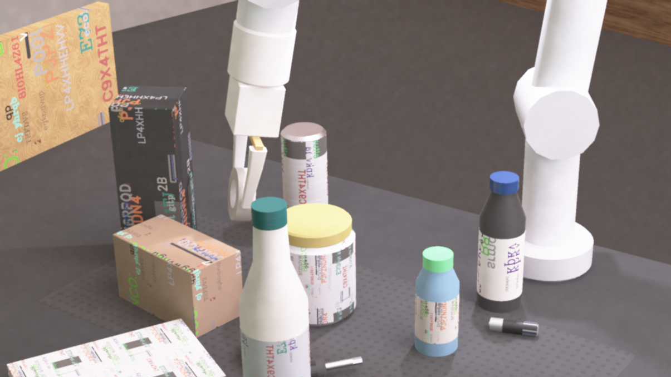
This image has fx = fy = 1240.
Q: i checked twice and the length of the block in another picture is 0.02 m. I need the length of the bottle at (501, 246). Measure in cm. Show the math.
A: Depth: about 130.5 cm
Opposite edges: (498, 312), (504, 171)
Size in pixels = sqrt((504 - 498)^2 + (312 - 171)^2) = 141 px
True size = depth * size in pixels / focal length = 130.5 * 141 / 1240 = 14.8 cm
